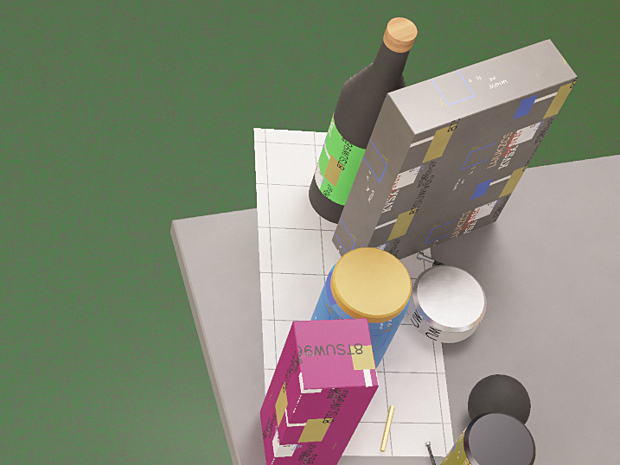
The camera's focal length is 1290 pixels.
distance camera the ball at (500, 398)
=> 1.34 meters
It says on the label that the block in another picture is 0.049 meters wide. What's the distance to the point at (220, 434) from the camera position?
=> 2.13 meters
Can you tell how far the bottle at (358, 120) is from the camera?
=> 1.34 meters
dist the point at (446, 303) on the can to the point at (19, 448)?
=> 0.92 meters
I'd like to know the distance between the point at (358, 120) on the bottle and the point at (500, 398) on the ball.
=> 0.32 meters
